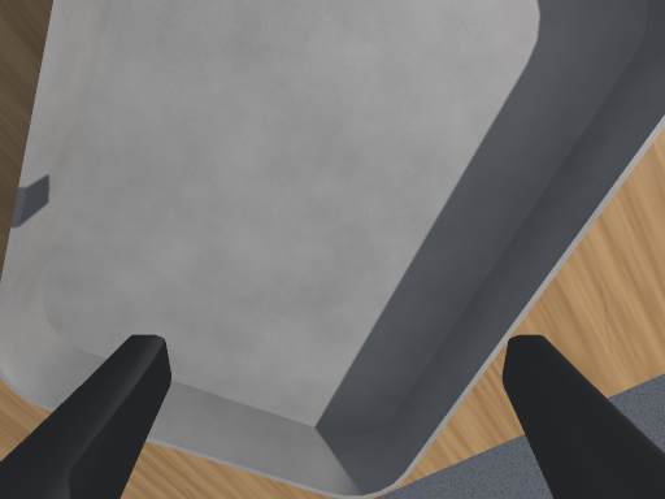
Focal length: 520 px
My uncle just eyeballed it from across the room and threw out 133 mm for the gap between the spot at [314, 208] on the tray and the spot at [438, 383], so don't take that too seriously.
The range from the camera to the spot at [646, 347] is 295 mm.
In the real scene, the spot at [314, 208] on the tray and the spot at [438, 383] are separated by 114 mm, point to point.
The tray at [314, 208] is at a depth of 254 mm.
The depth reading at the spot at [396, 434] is 300 mm.
